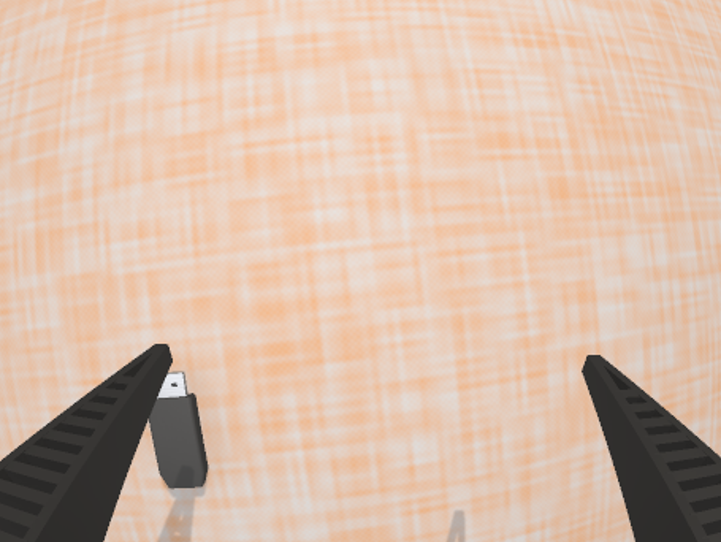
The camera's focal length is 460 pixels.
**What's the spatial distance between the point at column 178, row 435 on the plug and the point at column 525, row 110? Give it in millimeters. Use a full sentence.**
In the real scene, the point at column 178, row 435 on the plug and the point at column 525, row 110 are separated by 190 mm, point to point.

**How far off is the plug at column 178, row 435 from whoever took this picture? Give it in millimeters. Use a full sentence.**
Seen from the camera, the plug at column 178, row 435 lies at a depth of 153 mm.

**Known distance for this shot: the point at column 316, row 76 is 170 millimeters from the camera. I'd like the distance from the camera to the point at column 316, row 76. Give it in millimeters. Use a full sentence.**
The camera sees the point at column 316, row 76 at a depth of 170 mm.

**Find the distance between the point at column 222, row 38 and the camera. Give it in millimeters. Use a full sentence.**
The point at column 222, row 38 is at a depth of 168 mm.

